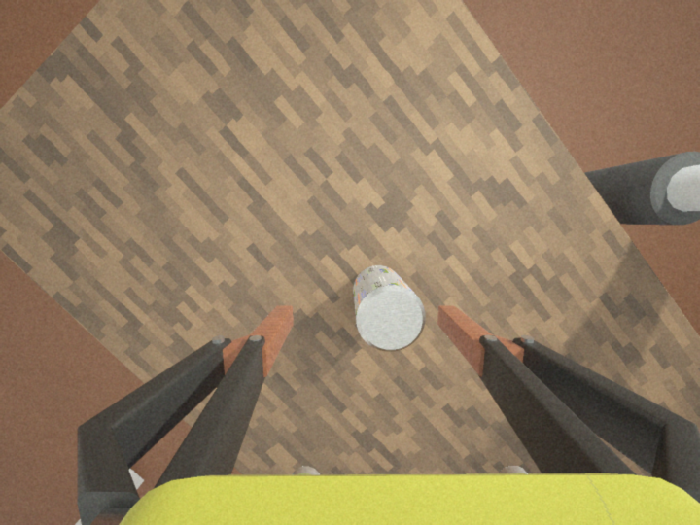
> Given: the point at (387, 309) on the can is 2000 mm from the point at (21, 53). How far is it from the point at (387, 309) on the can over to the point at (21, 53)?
2000 mm
